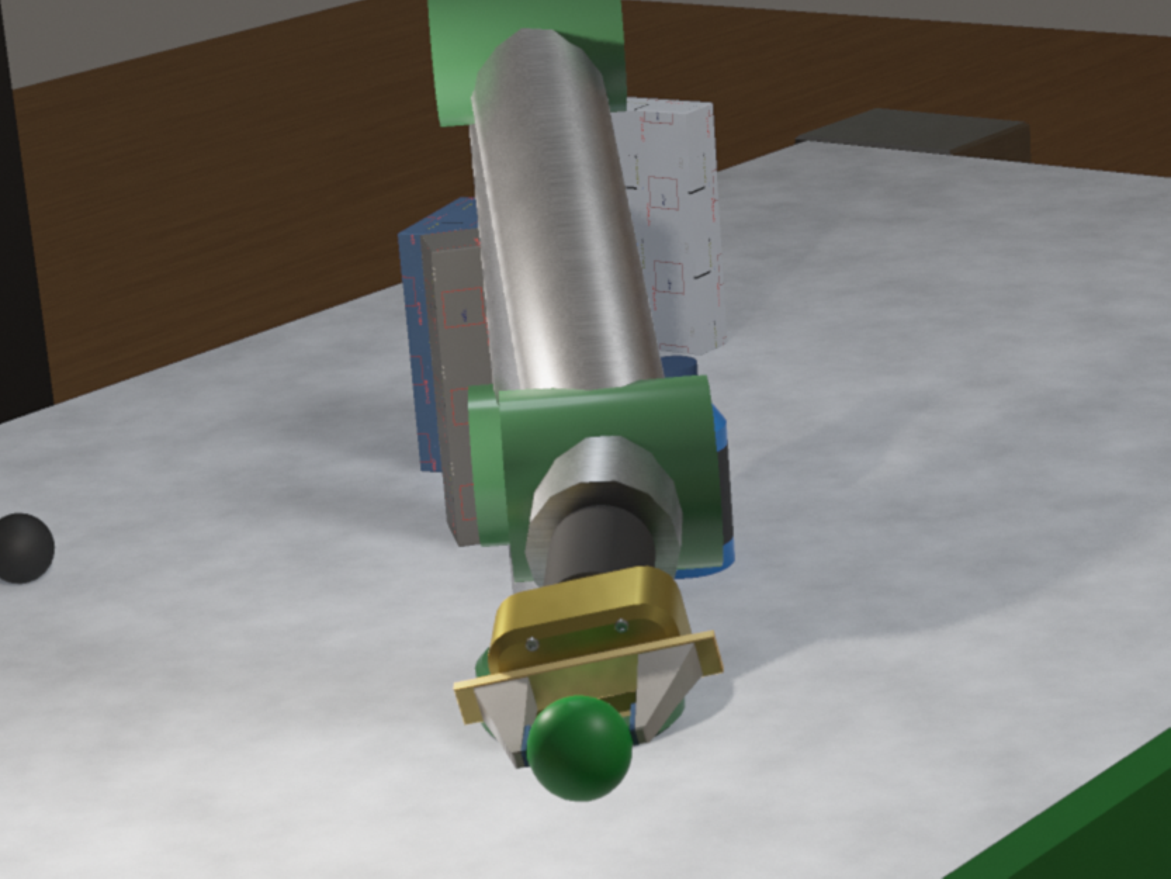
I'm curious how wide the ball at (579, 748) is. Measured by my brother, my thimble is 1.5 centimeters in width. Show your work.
Distance from the camera ≈ 106.1 cm
Opposite edges: (542, 711), (616, 785)
Apparent size = √((616 - 542)² + (785 - 711)²) = 105 px
Focal length ≈ 3040 px
Actual size = distance from the camera · apparent size / focal length = 106.1 · 105 / 3040 = 3.7 cm
